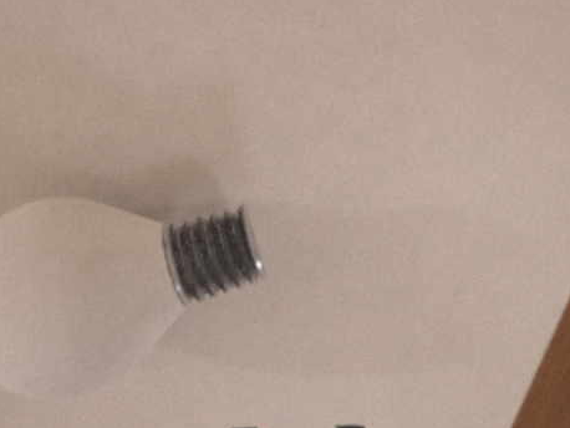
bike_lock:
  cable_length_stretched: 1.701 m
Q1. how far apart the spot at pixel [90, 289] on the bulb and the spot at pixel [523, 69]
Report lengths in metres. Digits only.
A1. 0.155

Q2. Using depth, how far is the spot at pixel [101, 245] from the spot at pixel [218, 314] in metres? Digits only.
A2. 0.068

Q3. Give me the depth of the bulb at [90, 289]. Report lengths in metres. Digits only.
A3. 0.189

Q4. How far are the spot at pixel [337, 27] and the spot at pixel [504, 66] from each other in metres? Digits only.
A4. 0.058

